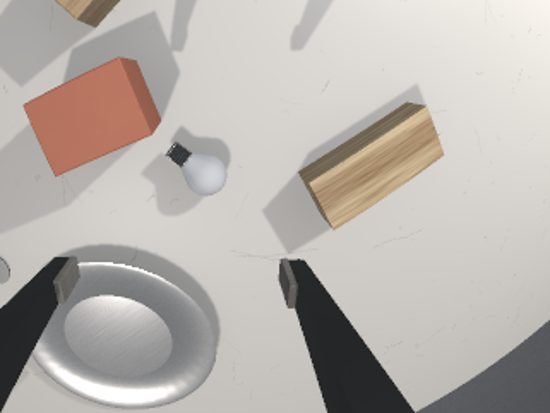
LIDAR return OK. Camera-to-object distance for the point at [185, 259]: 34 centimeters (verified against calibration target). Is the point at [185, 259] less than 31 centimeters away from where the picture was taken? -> No
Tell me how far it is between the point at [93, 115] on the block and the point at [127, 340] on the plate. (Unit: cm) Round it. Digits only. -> 25
